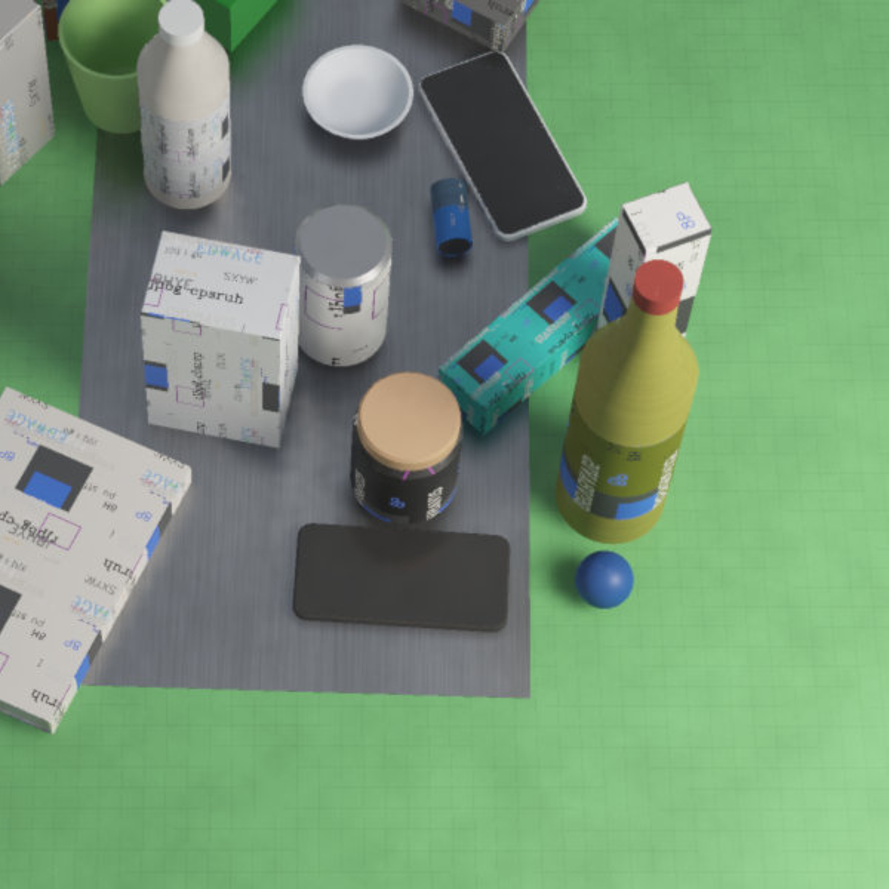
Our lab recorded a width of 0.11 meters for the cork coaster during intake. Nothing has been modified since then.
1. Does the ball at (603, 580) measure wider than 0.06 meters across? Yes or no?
No
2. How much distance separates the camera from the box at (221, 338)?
The z-distance from the camera to the box at (221, 338) is 2.05 meters.
